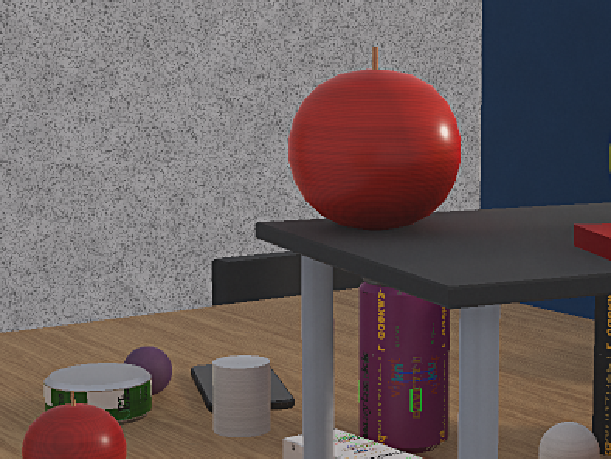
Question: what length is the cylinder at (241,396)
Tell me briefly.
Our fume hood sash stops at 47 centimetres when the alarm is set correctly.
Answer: Roughly 6.3 centimetres at its longest.

